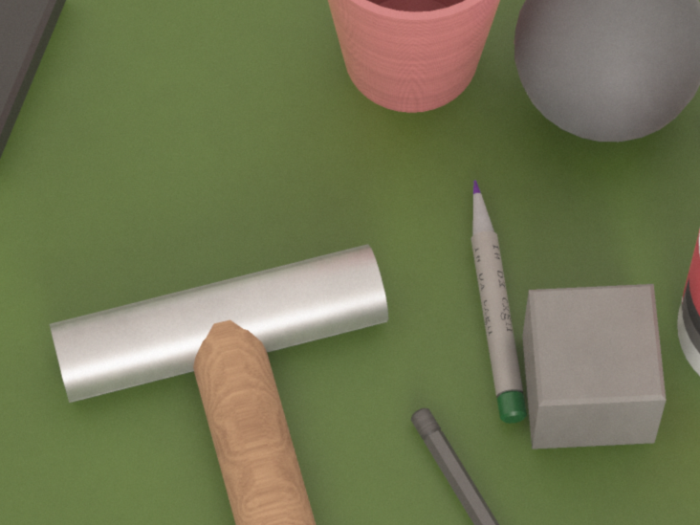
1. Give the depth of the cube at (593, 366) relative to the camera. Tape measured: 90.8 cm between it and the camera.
90.8 cm
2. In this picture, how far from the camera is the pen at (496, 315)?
about 95.2 cm
